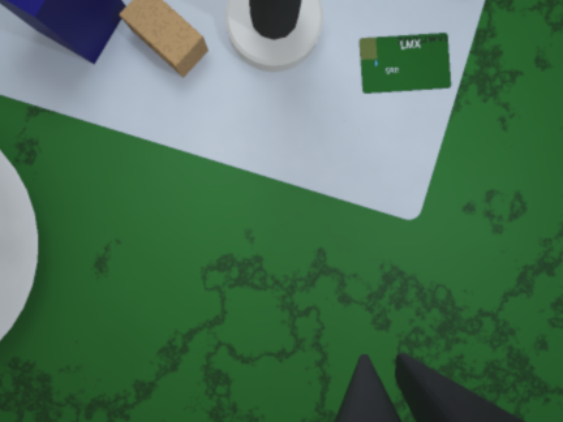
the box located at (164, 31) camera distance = 30.9 cm
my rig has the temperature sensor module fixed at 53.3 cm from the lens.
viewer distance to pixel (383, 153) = 35.4 cm
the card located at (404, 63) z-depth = 35.1 cm
